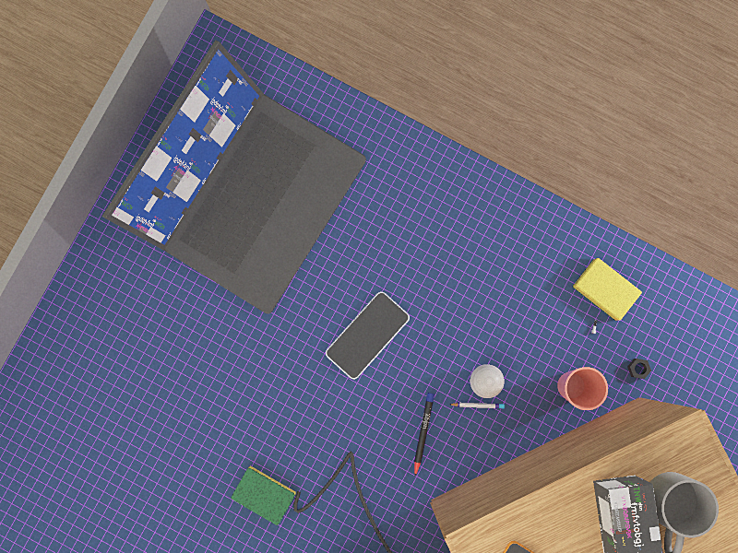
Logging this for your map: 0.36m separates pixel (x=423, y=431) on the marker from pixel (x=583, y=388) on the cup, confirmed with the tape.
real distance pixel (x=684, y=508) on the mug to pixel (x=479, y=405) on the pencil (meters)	0.51
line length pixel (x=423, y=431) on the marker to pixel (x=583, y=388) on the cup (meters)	0.36
